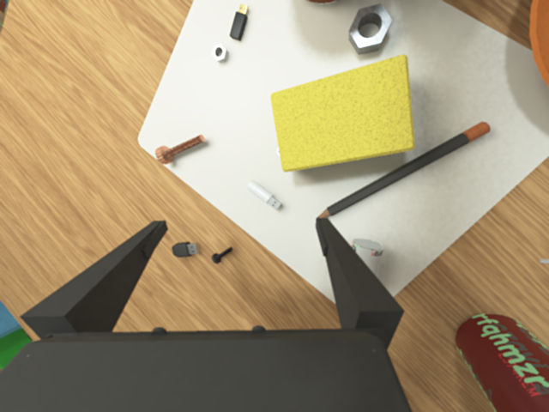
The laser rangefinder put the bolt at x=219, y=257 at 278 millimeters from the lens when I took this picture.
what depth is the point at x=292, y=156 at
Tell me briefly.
That's 194 millimeters.
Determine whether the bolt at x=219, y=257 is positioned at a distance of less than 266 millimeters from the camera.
no
